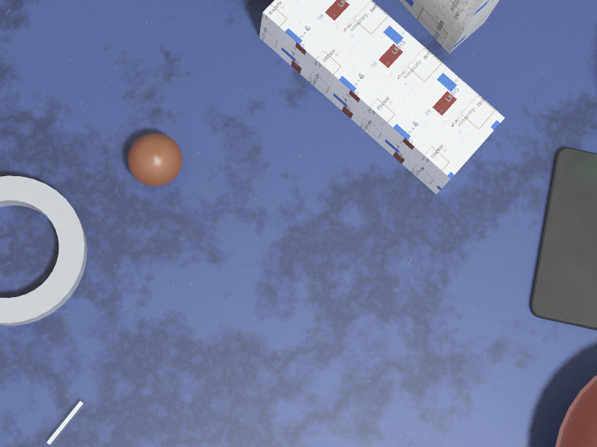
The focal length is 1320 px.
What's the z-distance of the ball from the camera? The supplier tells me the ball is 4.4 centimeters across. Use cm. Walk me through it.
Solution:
Actual size = 4.4 cm (your figure)
Endpoints: (128, 159), (181, 159)
Size in the image = 181 - 128 = 53 px
Depth = focal length × actual size / size in the image = 1320 × 4.4 / 53 = 109.6 cm
